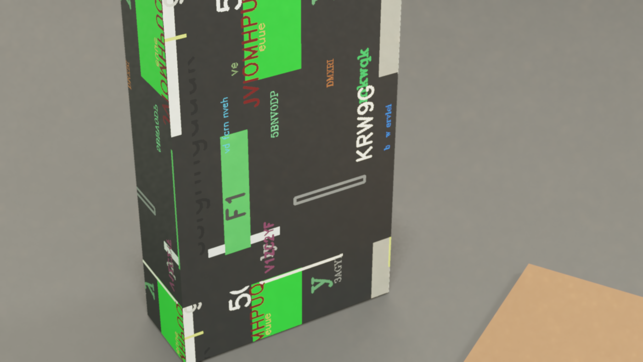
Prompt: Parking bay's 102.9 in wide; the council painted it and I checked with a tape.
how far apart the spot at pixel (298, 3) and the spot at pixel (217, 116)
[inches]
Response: Roughly 1.9 in.

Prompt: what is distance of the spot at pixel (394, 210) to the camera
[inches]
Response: Roughly 23 in.

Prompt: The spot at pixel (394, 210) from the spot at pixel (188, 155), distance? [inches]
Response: Roughly 6.5 in.

